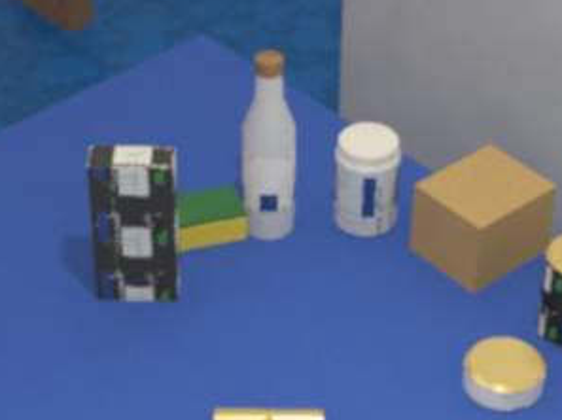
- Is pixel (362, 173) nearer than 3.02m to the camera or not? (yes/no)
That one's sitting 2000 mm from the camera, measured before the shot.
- Yes.
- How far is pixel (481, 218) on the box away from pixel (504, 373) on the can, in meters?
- 0.2m.
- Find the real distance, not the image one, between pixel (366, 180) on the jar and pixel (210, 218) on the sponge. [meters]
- 0.18m.
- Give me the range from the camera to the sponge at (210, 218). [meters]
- 2.02m.
